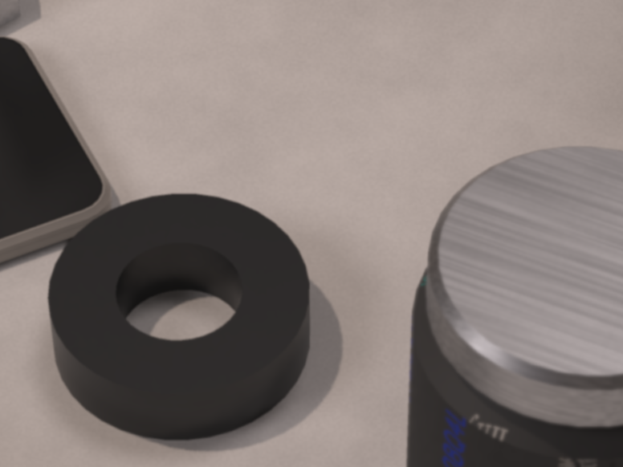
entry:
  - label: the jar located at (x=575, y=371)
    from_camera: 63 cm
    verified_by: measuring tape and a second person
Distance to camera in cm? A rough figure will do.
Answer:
63 cm
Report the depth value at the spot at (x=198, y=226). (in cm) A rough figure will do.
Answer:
Approximately 88 cm
